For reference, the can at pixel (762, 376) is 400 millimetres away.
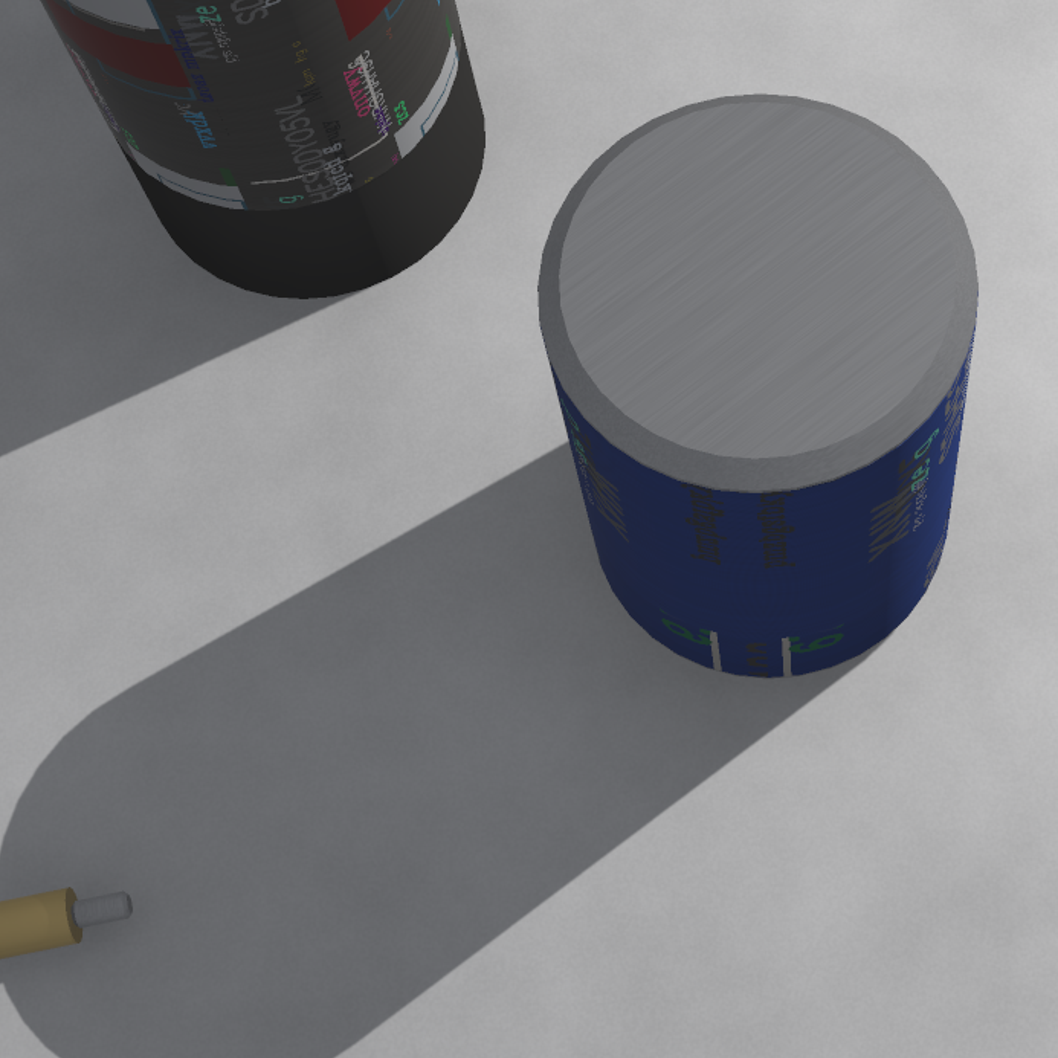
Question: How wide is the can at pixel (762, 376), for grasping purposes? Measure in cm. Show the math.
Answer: Distance = 40.0 cm (given)
Opposite edges: (568, 434), (974, 333)
Size in pixels = √((974 - 568)² + (434 - 333)²) = 418 px
Focal length ≈ 2400 px
Physical size = distance · size in pixels / focal length = 40.0 · 418 / 2400 = 7.0 cm
